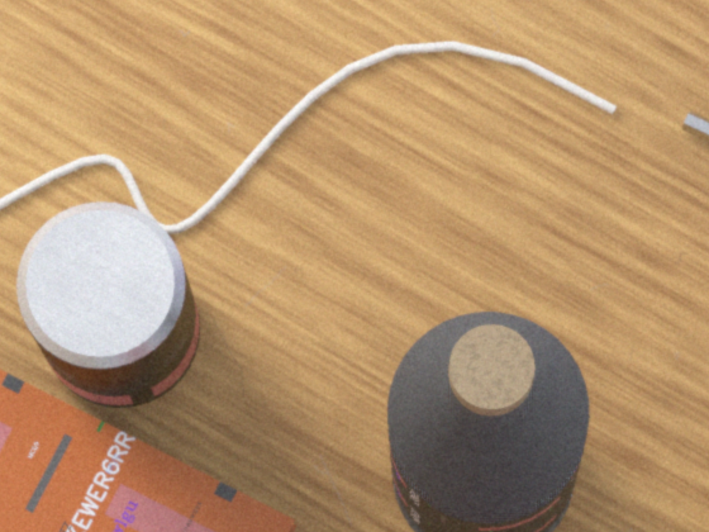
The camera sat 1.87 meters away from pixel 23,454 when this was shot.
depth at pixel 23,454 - 1.87 meters
